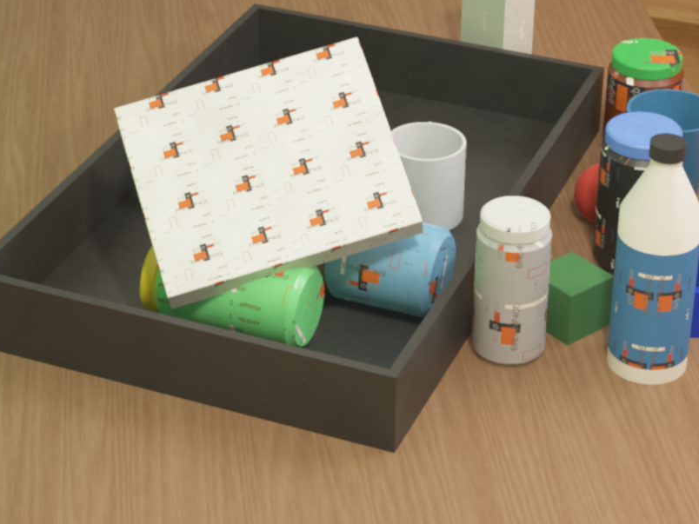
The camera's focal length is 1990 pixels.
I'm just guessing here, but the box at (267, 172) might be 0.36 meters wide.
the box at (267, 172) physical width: 0.23 meters
